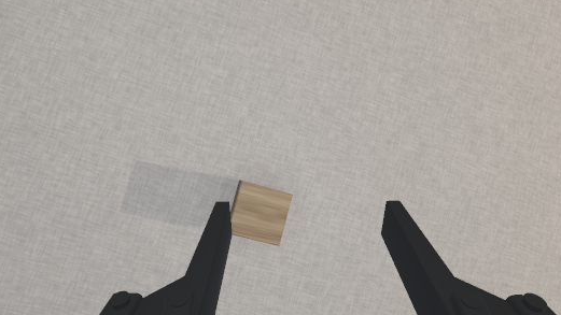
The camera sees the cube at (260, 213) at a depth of 29.9 cm.
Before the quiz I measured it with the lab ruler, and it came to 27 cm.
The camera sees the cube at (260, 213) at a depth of 27 cm.
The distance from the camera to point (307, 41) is 33.5 cm.
